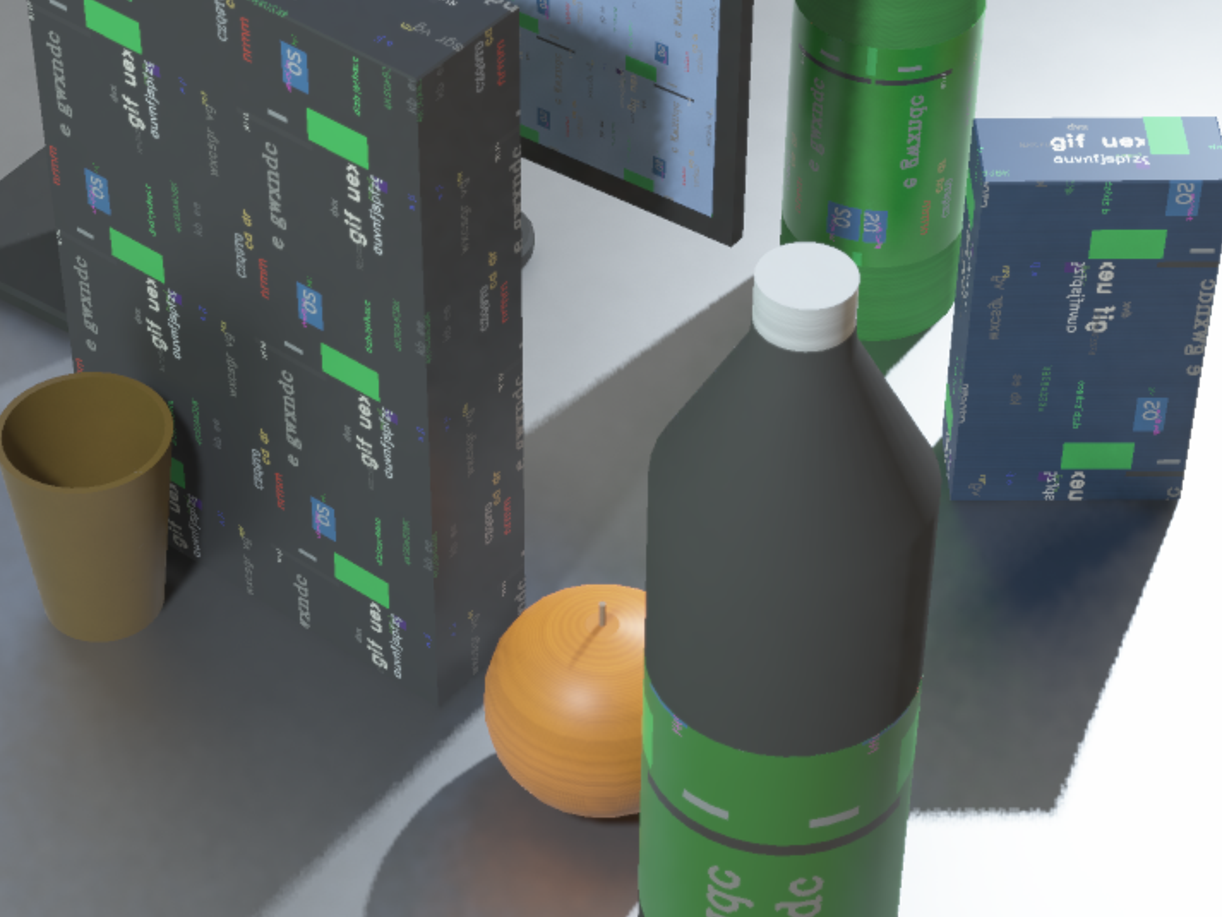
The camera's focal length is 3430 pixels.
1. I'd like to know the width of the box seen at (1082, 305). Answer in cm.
10
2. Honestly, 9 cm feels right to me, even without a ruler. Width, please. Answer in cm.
10
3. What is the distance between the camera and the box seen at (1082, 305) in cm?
129
